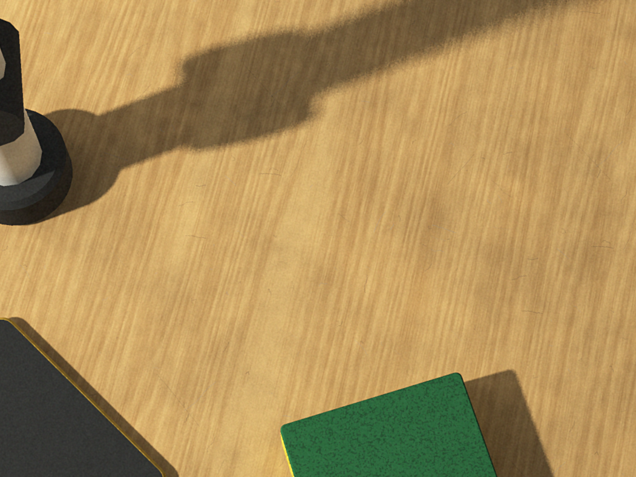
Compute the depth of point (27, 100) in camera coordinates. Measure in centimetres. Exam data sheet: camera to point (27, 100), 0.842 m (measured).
84.2
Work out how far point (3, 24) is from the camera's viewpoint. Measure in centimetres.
71.2
